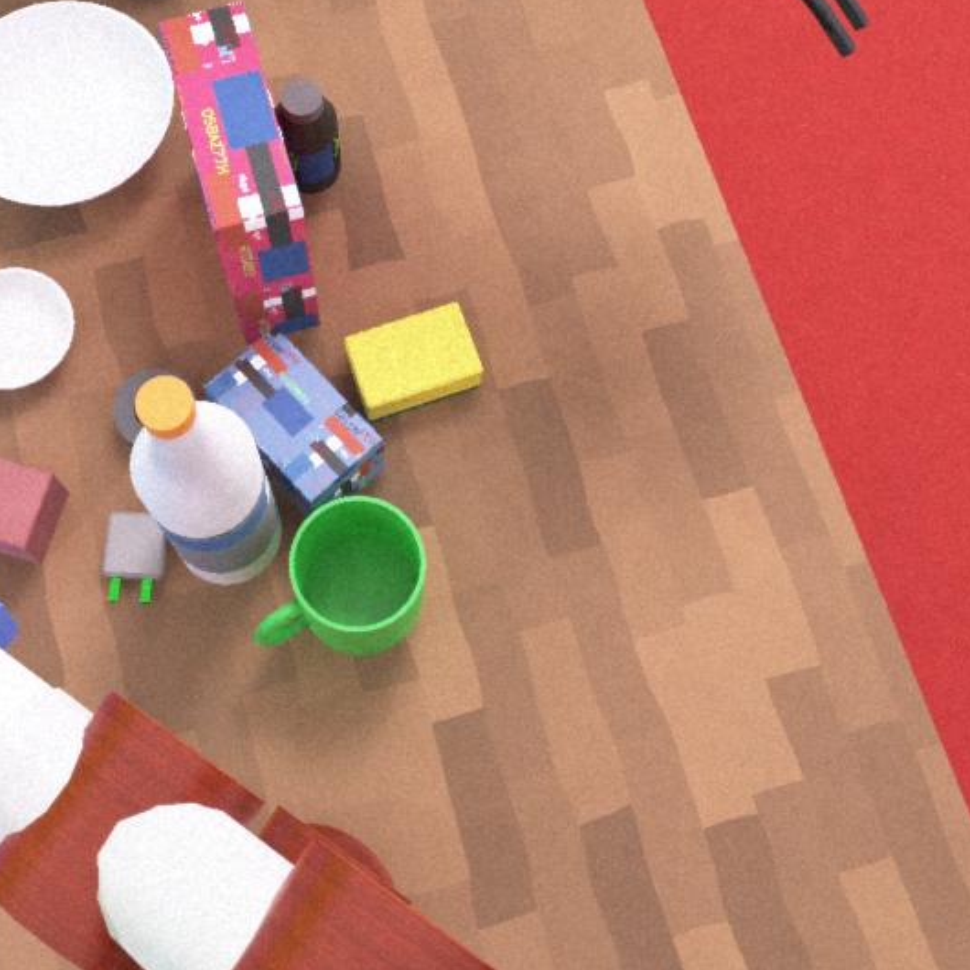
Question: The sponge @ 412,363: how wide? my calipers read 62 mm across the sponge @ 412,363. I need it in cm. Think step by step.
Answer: True size = 6.2 cm (from the question)
Answer: 6.2 cm
